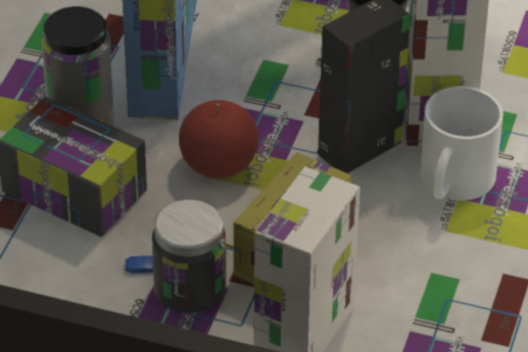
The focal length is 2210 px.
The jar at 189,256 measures 0.07 metres across.
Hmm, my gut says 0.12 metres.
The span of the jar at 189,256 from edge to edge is 0.07 metres.
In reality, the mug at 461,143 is 0.08 metres wide.
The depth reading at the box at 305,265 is 2.01 metres.
